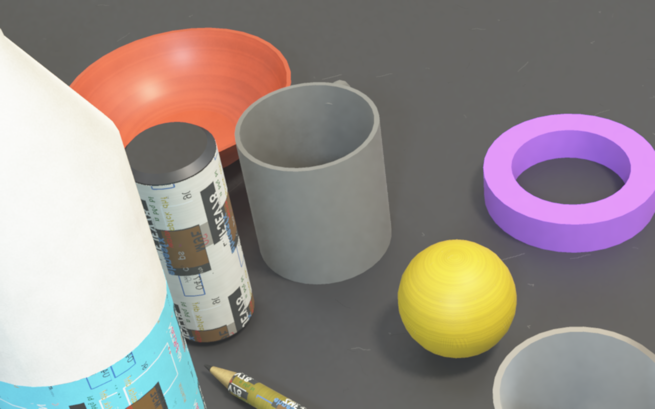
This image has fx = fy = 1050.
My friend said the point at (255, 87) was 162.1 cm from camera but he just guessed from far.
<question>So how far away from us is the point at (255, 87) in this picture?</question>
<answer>80 cm</answer>
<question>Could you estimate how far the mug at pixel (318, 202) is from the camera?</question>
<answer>61.6 cm</answer>
